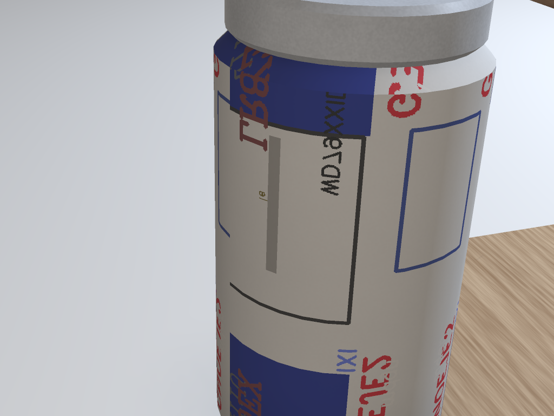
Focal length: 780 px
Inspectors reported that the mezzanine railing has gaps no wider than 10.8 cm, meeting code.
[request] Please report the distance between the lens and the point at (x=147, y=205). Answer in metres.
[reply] 0.425 meters
